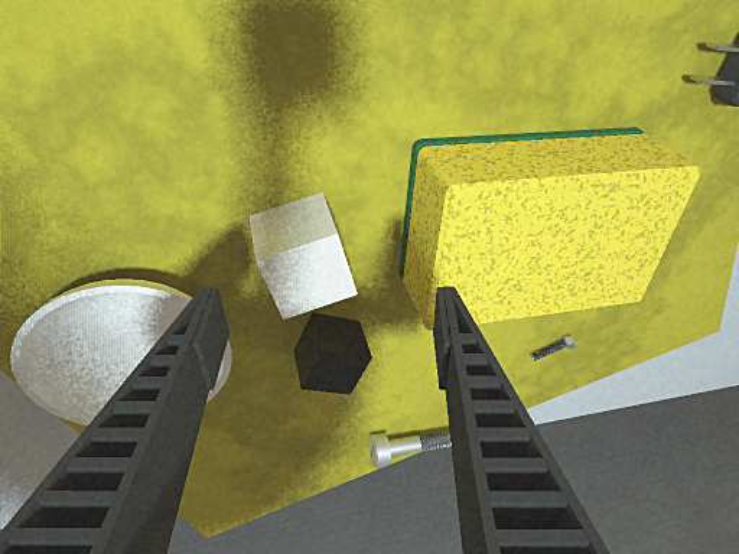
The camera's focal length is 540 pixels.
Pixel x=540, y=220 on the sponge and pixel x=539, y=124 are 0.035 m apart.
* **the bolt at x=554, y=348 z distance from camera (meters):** 0.227
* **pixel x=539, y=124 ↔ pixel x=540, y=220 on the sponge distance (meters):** 0.035
